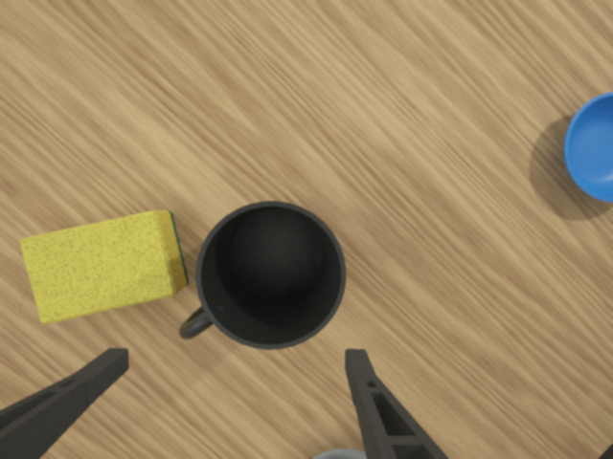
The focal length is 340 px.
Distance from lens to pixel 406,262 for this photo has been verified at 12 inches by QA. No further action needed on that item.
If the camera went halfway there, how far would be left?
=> That would be 6 inches.
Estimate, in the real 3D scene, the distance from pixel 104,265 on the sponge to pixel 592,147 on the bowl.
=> It comes to 16.5 inches.
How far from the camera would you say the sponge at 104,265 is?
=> Depth: 9.9 inches.
